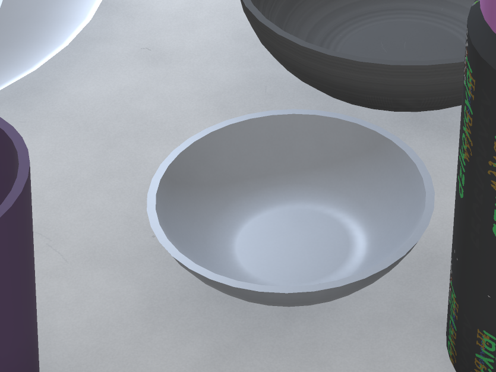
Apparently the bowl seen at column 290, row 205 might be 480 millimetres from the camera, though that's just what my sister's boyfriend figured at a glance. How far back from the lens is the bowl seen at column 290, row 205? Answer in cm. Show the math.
Physical size ~ 9.7 cm
Edge pixels: (147, 207), (433, 207)
Size in the image = 433 - 147 = 286 px
Focal length ~ 1330 px
Depth = focal length * physical size / size in the image = 1330 * 9.7 / 286 = 45.1 cm
